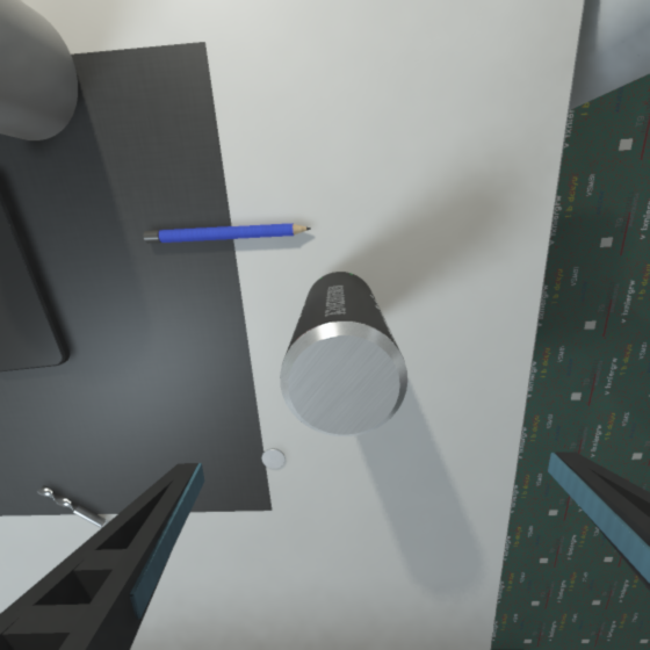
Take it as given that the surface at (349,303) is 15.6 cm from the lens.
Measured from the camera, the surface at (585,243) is 105.1 cm away.
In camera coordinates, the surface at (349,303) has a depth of 15.6 cm.
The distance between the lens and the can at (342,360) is 12.9 cm.
